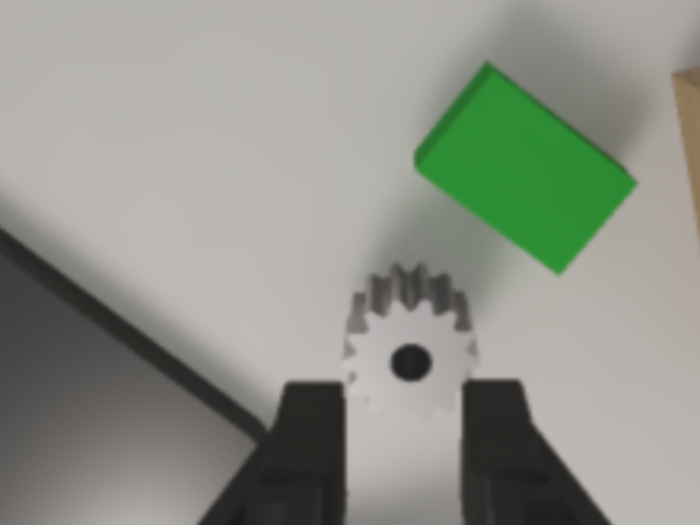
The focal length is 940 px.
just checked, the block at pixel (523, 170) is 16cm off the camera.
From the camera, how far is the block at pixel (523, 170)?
16cm.

